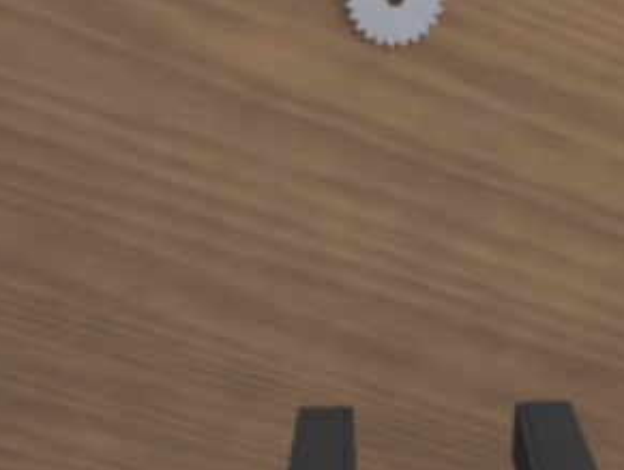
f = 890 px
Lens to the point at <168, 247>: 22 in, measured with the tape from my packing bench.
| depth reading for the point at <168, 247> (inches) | 22 |
